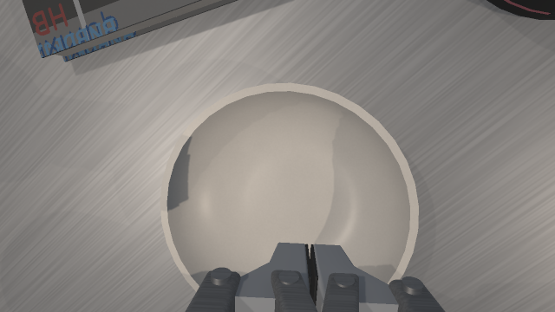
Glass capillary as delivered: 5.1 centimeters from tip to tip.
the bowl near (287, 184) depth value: 15.6 centimeters
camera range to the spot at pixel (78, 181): 17.7 centimeters
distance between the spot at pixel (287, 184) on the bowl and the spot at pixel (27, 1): 13.9 centimeters
